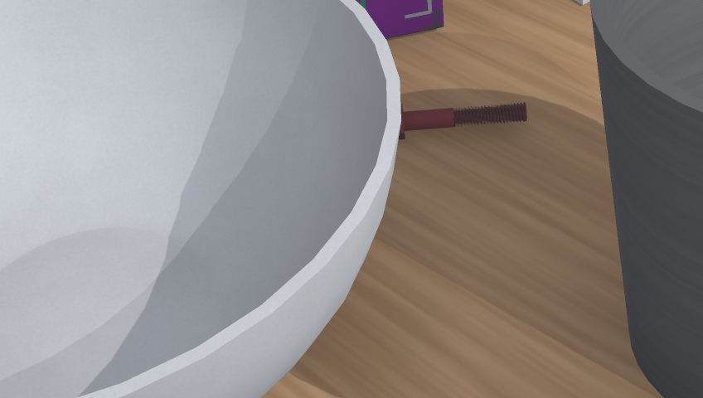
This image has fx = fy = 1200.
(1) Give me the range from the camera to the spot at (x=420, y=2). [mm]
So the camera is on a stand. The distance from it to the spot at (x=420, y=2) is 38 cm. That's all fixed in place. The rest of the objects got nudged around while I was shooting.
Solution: 380 millimetres
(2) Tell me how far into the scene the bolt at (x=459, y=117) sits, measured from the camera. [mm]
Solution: Around 349 millimetres
